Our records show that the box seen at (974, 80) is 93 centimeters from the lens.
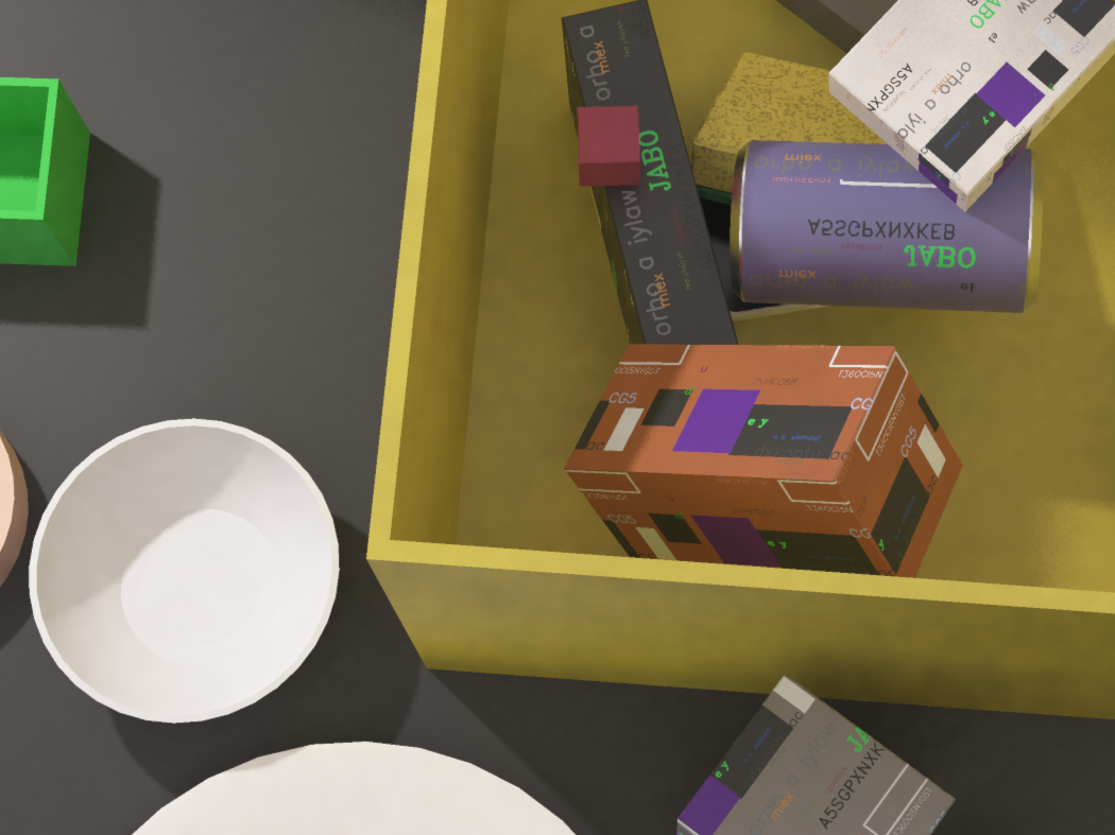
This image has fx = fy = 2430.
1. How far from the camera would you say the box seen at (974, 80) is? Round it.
93 centimeters.
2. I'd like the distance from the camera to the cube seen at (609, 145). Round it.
97 centimeters.
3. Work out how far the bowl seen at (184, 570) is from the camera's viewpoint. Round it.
105 centimeters.
